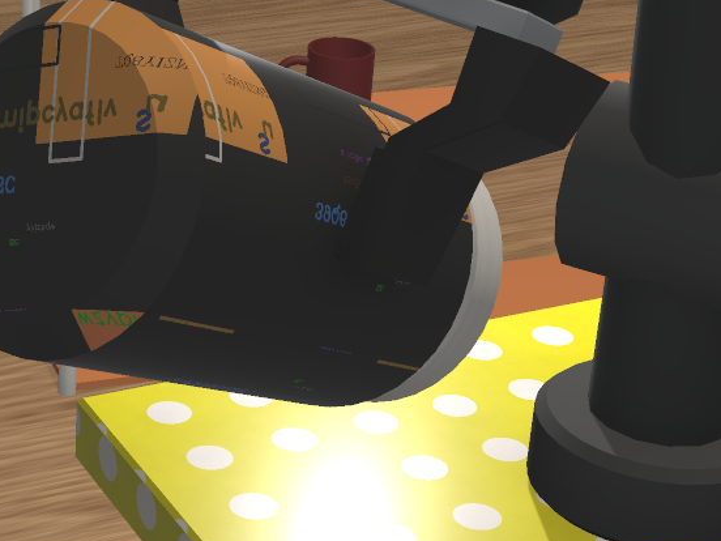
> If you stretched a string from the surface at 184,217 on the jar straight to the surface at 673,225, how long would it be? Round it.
0.36 metres.
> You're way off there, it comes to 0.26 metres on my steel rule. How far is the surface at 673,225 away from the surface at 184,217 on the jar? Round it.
0.26 metres.
